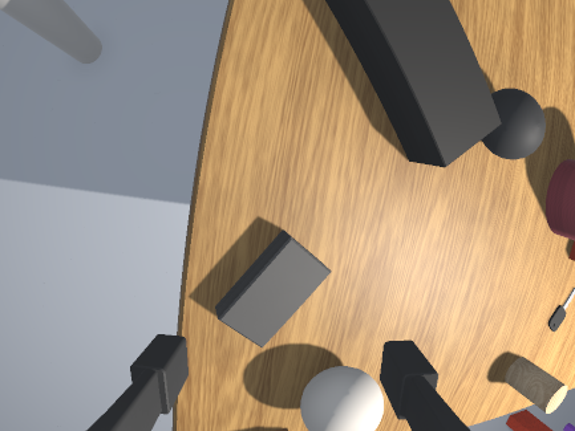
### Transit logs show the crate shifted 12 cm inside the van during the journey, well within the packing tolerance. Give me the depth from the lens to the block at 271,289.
21 cm or so.

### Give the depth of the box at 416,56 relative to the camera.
That's 18 cm.

